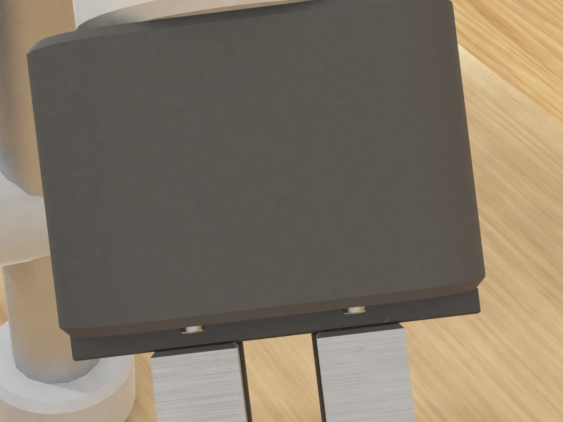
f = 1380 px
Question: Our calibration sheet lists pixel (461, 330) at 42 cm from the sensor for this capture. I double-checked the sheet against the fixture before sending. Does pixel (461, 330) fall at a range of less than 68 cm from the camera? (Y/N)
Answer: Y

